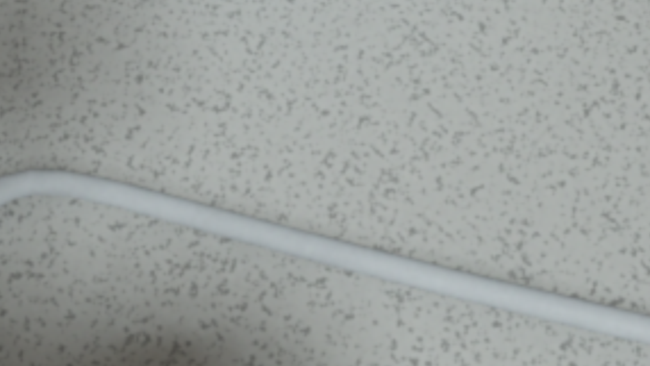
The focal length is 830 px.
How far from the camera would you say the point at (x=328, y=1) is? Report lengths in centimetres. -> The depth is 22.3 centimeters.
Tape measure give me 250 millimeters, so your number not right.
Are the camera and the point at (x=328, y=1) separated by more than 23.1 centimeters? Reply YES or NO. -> YES
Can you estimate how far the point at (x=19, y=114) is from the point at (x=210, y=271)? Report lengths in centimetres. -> 7.5 centimeters
